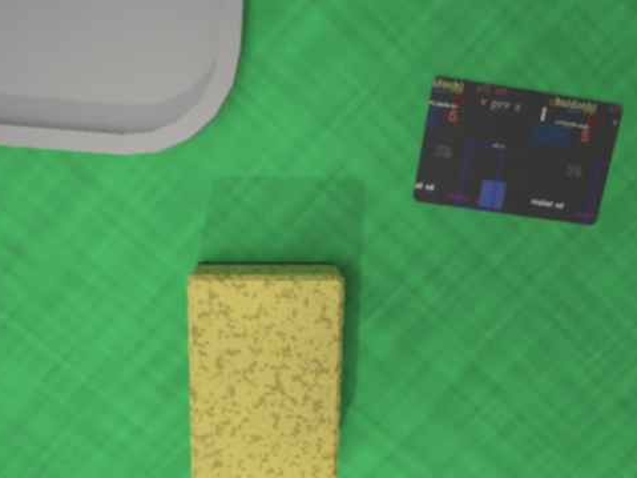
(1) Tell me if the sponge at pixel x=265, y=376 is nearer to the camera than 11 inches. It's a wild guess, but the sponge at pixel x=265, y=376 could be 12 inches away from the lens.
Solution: Yes.
